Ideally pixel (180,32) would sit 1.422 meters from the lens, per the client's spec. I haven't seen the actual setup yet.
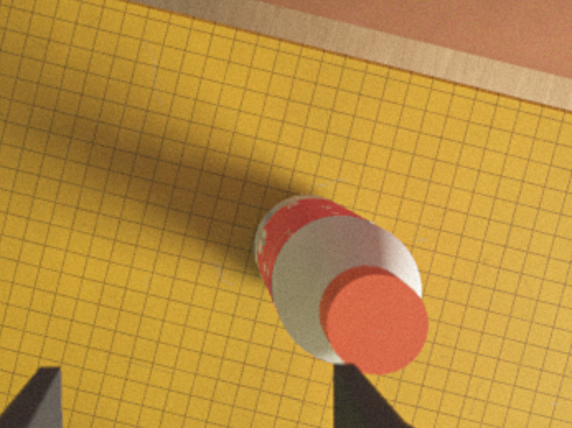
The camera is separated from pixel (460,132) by 0.325 meters.
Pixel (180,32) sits 0.3 meters from the camera.
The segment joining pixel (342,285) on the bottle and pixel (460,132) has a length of 0.153 meters.
